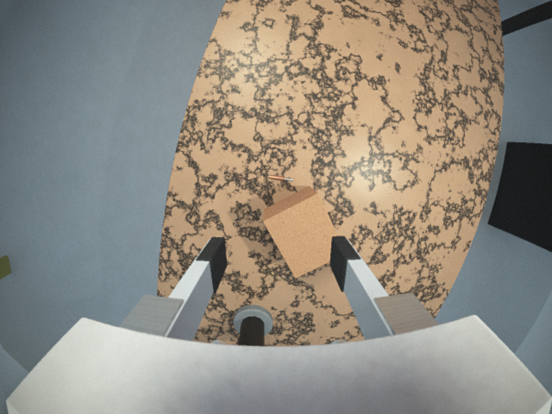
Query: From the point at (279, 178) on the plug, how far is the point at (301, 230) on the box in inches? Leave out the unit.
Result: 4.5
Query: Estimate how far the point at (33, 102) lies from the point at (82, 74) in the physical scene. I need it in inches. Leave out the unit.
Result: 25.4
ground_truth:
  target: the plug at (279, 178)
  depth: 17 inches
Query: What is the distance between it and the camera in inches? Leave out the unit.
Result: 17
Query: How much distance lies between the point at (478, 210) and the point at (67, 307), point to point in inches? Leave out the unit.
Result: 109
